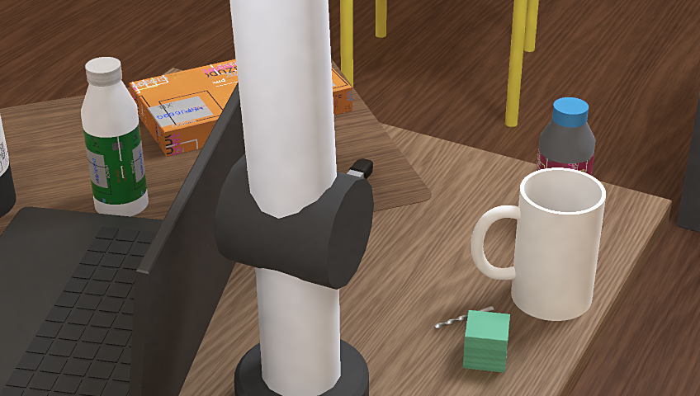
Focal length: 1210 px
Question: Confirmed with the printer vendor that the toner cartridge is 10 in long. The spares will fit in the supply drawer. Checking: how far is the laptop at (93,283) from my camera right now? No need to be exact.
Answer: around 39 in

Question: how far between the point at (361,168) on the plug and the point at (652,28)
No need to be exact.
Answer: around 86 in

